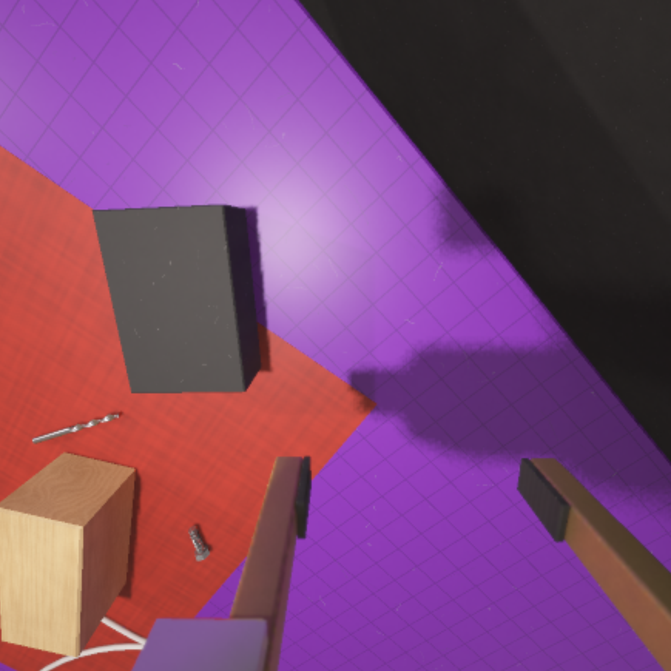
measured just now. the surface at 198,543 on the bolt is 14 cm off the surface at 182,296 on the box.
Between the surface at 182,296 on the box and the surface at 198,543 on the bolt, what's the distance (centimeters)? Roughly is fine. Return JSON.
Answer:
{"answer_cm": 14}
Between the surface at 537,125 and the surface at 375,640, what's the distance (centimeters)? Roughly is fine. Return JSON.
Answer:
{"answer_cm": 39}
